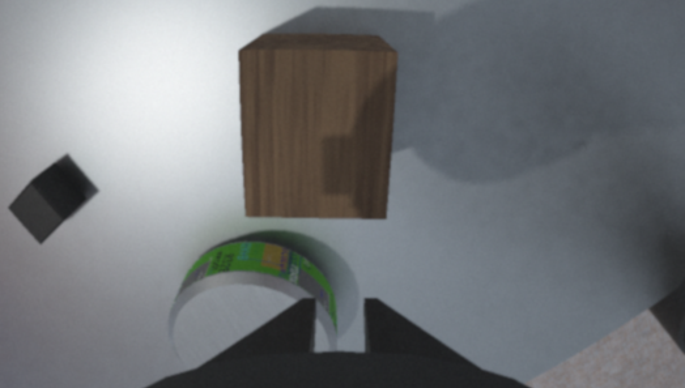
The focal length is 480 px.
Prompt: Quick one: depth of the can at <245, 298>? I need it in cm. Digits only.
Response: 20.6

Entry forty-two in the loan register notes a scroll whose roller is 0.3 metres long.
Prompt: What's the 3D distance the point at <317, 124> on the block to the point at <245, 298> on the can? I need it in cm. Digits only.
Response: 9.5

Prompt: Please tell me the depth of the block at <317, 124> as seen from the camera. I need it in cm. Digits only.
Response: 15

